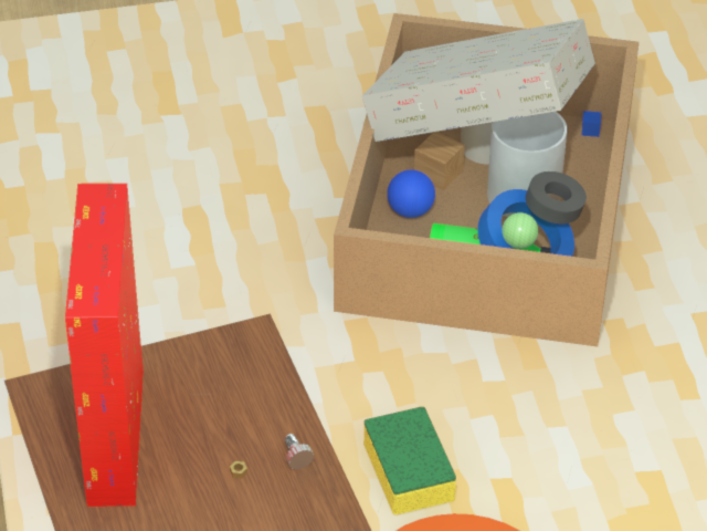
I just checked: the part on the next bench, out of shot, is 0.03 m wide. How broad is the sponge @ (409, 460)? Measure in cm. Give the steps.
Depth ≈ 233.3 cm
Endpoints: (376, 474), (442, 446)
Size in the image = sqrt((442 - 376)^2 + (474 - 446)^2) = 72 px
Focal length ≈ 2240 px
True size = depth * size in the image / focal length = 233.3 * 72 / 2240 = 7.5 cm
